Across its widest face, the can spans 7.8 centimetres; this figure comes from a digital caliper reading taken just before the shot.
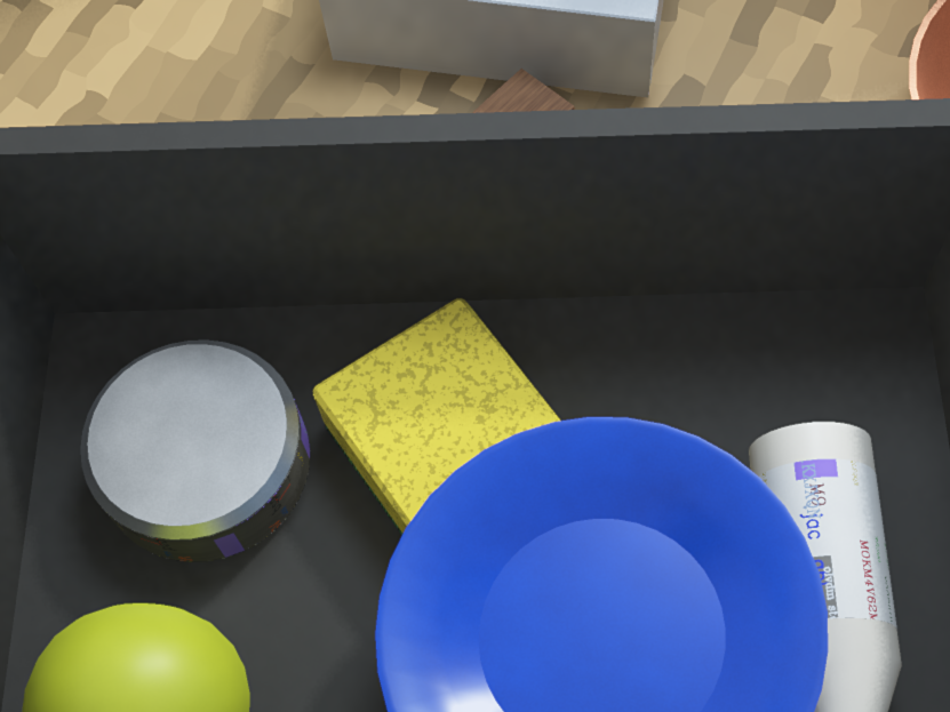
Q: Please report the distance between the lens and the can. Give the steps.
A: True span ≈ 7.8 cm (given)
Edges: (97, 501), (294, 402)
Apparent span = √((294 - 97)² + (501 - 402)²) = 220 px
Focal length ≈ 1400 px
Distance = focal length × true span / apparent span = 1400 × 7.8 / 220 = 49.6 cm
